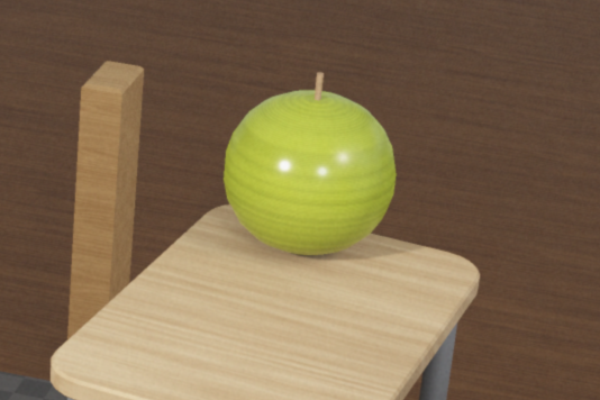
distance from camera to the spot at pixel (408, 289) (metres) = 0.743
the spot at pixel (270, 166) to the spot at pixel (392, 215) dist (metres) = 2.241
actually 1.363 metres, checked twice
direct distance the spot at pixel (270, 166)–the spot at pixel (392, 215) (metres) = 1.363
